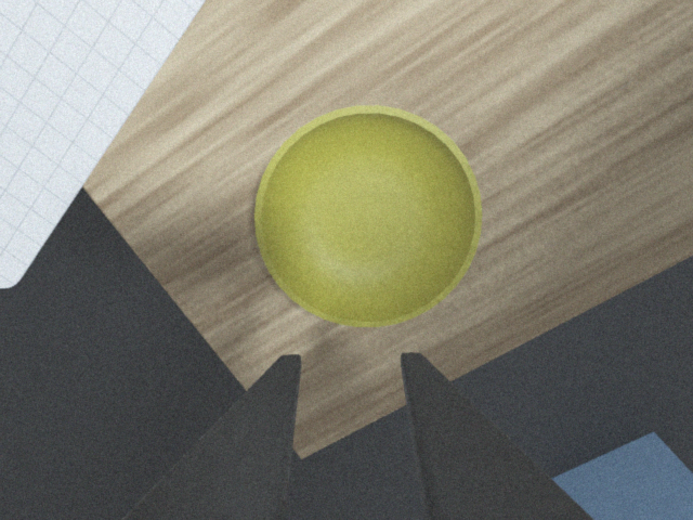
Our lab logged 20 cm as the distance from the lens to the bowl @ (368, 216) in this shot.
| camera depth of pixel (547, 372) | 113 cm. |
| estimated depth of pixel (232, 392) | 116.3 cm. |
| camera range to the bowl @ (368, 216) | 20 cm. |
